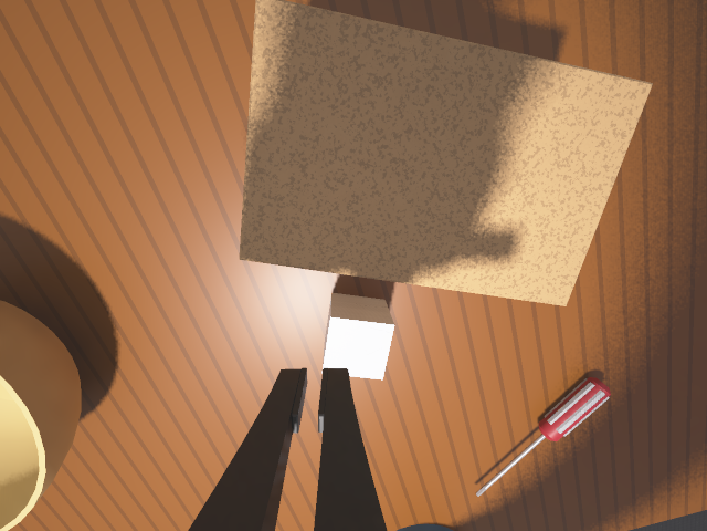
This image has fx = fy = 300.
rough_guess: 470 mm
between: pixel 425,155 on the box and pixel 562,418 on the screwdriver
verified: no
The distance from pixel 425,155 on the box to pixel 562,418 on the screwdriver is 235 mm.
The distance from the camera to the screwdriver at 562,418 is 223 mm.
